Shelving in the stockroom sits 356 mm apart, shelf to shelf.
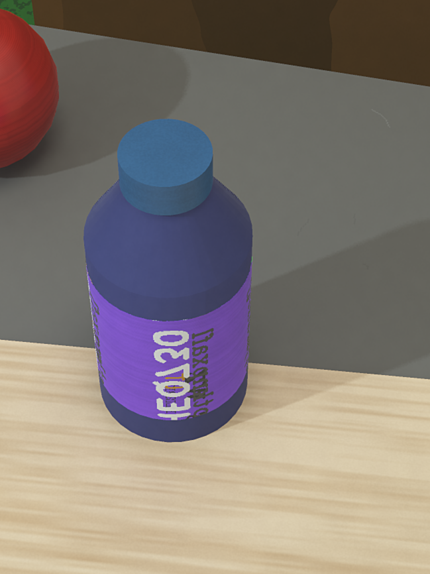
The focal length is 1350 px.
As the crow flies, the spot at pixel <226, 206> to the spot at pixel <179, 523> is 118 mm.
